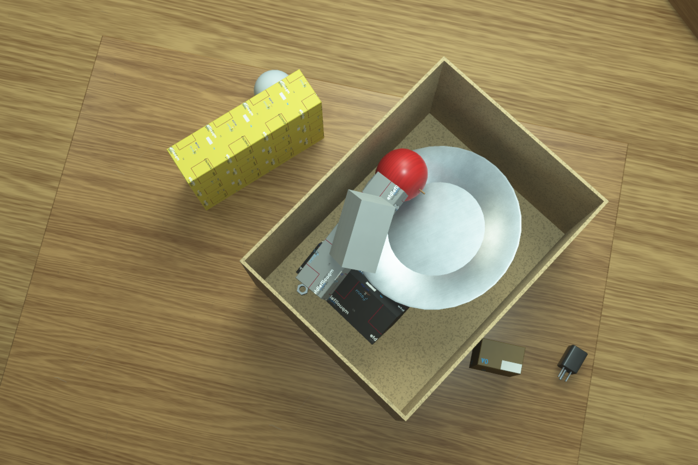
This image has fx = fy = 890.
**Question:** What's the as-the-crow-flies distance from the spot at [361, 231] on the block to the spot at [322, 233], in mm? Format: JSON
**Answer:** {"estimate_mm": 242}

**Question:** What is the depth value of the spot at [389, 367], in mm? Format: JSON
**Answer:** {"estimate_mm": 1356}

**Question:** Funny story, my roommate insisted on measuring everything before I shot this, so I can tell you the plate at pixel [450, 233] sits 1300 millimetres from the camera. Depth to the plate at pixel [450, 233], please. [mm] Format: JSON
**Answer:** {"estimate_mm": 1300}

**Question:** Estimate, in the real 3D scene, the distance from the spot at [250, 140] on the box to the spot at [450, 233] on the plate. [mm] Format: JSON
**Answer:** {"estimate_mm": 321}

